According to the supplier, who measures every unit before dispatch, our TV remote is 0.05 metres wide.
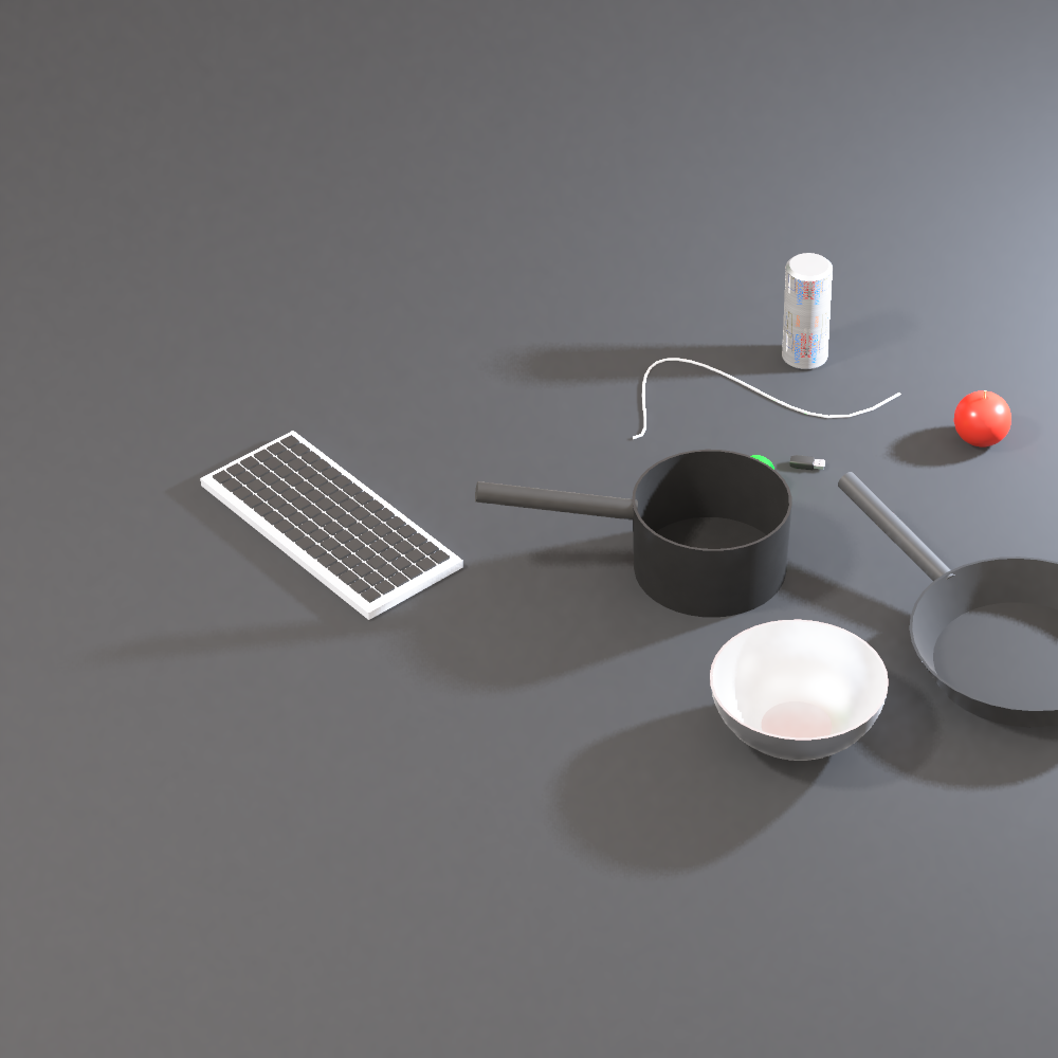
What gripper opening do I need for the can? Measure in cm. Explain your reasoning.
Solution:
Depth ≈ 388.6 cm
Edges: (784, 310), (830, 312)
Apparent size = √((830 - 784)² + (312 - 310)²) = 46 px
Focal length ≈ 3390 px
Physical size = depth × apparent size / focal length = 388.6 × 46 / 3390 = 5.3 cm
